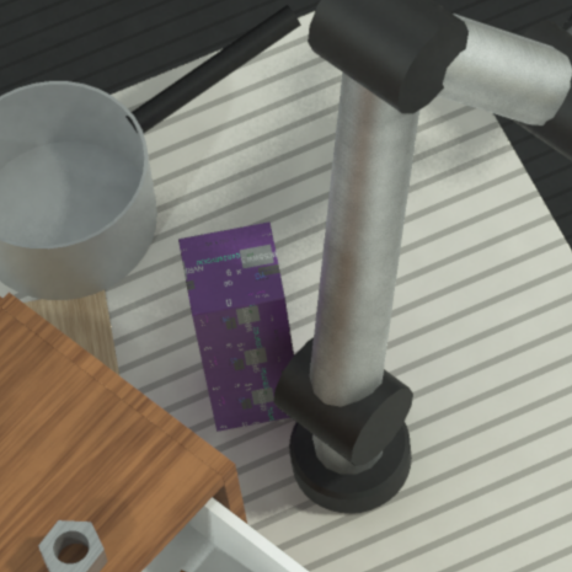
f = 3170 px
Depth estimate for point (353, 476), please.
about 2.65 m
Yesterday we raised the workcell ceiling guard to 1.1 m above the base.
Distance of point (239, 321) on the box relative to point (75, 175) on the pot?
about 0.35 m
